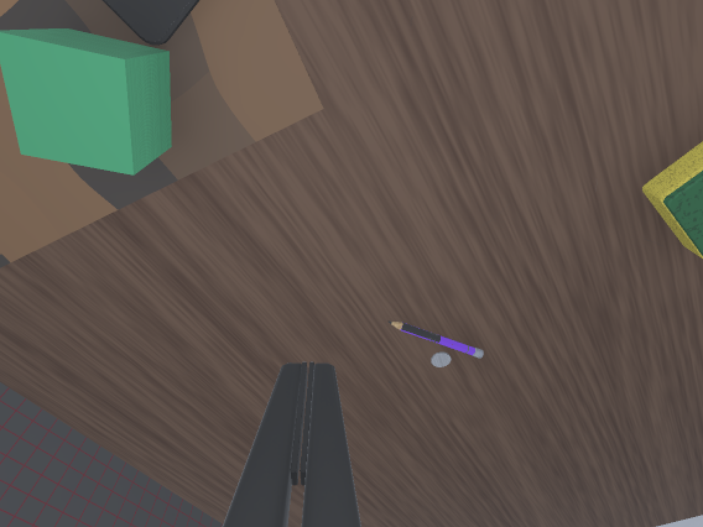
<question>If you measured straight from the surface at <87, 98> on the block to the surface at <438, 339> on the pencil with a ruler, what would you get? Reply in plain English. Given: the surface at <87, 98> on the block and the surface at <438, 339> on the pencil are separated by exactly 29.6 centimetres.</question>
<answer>Straight line: 29.6 centimetres.</answer>
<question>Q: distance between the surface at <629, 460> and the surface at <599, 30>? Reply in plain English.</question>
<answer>It comes to 46.6 centimetres.</answer>
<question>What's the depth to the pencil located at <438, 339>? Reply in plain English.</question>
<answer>Depth: 34.6 centimetres.</answer>
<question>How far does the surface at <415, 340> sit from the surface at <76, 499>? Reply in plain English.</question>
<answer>It comes to 57.9 centimetres.</answer>
